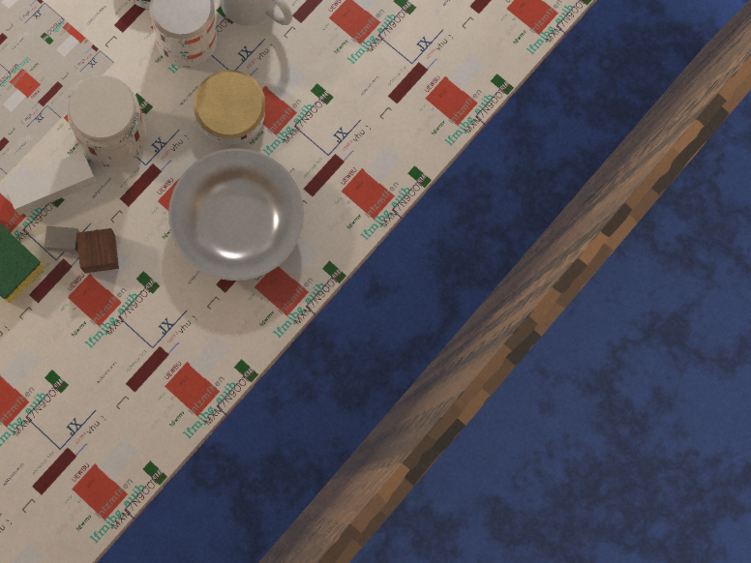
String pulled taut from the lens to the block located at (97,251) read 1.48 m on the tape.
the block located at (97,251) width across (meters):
0.04
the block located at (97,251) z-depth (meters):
1.48
